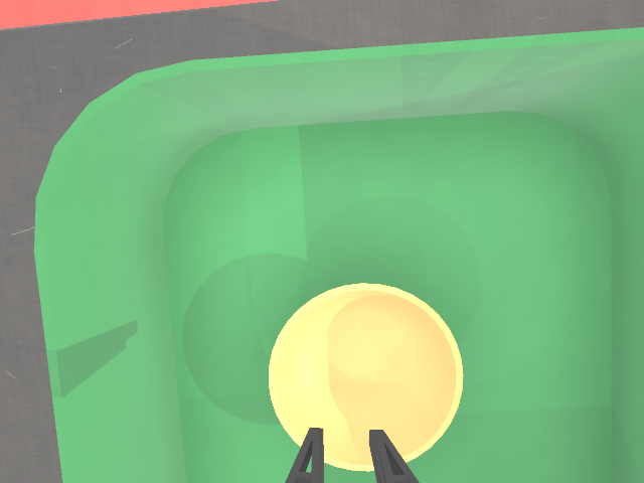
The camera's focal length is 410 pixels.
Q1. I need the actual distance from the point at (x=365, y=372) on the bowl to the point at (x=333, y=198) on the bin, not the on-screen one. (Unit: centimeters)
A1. 9 centimeters

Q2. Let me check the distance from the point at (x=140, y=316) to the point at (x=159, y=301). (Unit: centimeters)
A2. 2.1 centimeters

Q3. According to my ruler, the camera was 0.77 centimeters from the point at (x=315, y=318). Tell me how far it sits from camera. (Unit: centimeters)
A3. I think there's been a mix-up: it looks like 19.7 centimeters, not 0.77 centimeters.

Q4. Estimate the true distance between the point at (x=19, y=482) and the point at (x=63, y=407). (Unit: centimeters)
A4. 15.4 centimeters

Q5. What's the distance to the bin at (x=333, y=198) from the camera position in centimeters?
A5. 20.4 centimeters

